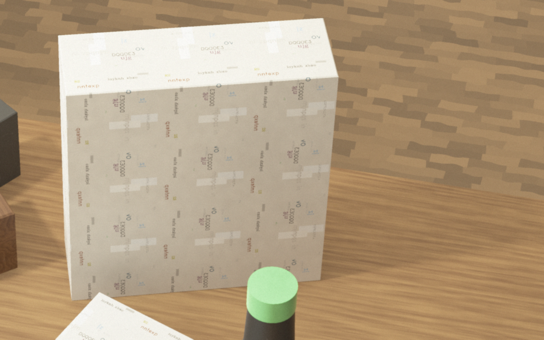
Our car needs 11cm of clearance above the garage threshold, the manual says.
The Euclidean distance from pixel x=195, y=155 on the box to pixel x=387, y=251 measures 21cm.
